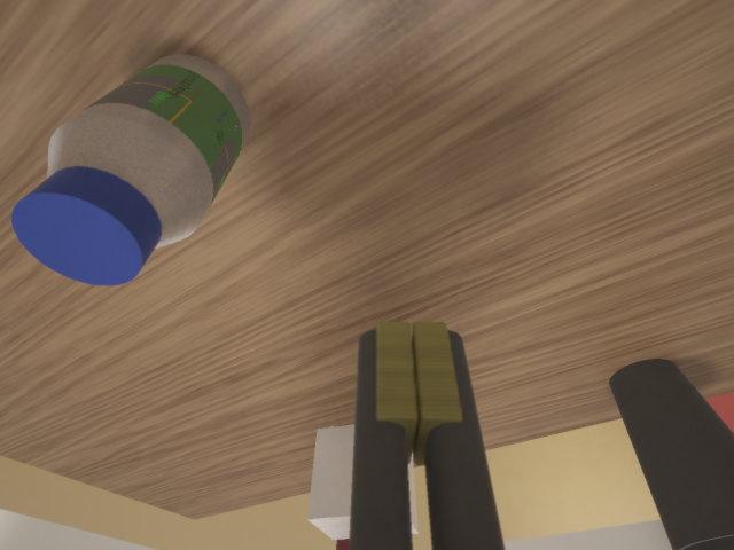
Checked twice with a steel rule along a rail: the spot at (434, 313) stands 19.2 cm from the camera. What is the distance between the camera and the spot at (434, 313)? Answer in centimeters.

19.2

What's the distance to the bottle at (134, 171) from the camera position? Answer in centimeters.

7.9

